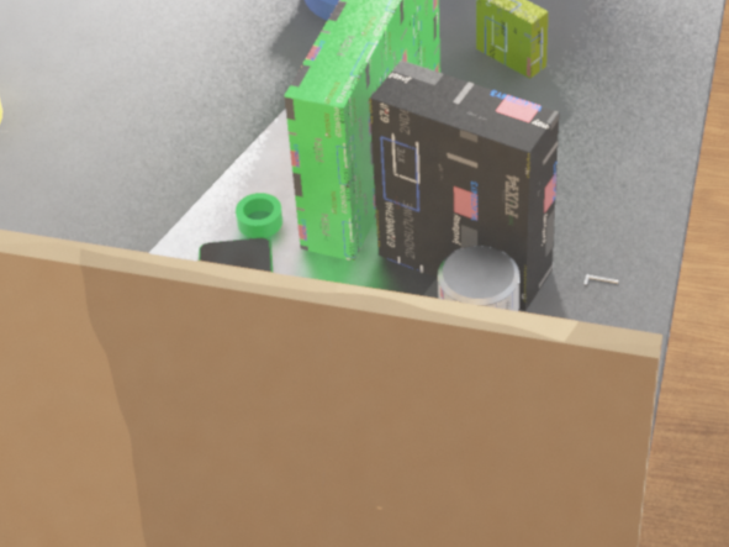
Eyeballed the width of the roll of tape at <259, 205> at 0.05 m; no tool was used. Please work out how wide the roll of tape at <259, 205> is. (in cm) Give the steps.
Depth ≈ 175.8 cm
Edge pixels: (236, 217), (281, 213)
Size in pixels = √((281 - 236)² + (217 - 213)²) = 45 px
Focal length ≈ 1710 px
Physical size = depth · size in pixels / focal length = 175.8 · 45 / 1710 = 4.6 cm
